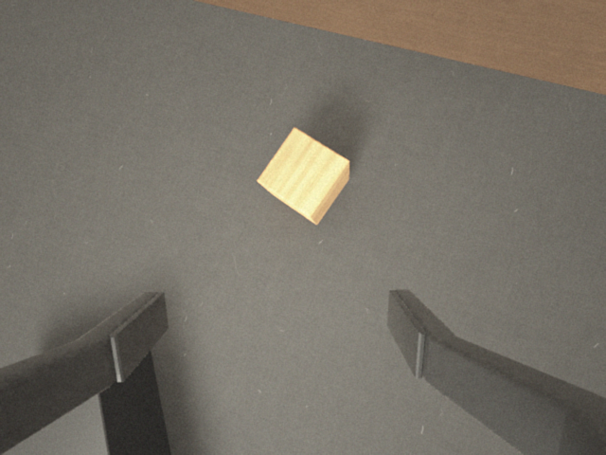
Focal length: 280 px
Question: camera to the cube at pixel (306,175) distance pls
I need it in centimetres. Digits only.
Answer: 21

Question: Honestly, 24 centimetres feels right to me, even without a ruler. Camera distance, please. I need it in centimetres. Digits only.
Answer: 21

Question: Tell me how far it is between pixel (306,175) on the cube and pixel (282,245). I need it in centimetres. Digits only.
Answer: 8

